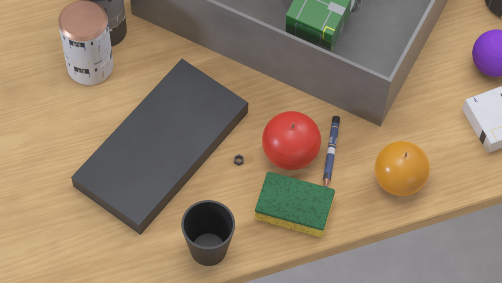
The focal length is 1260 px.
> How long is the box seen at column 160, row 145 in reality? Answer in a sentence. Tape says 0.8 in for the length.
It looks closer to 0.8 ft, so I'd double-check that 0.8 in.
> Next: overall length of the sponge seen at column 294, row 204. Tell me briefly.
Maybe 0.3 ft.
